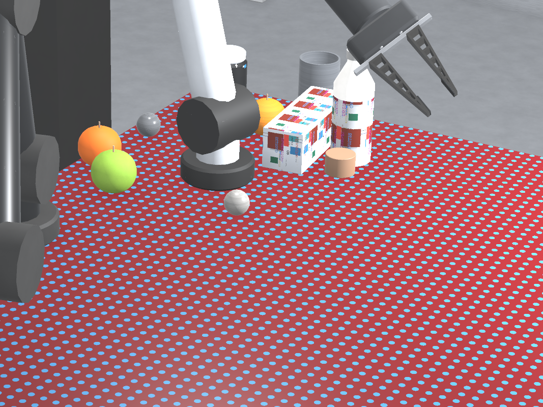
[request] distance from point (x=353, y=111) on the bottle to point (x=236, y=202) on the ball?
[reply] 0.28 m
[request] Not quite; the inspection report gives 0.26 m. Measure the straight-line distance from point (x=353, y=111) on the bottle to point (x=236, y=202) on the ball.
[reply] 0.26 m
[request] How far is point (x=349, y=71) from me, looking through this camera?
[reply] 2.4 m
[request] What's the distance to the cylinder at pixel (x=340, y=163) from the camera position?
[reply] 2.4 m
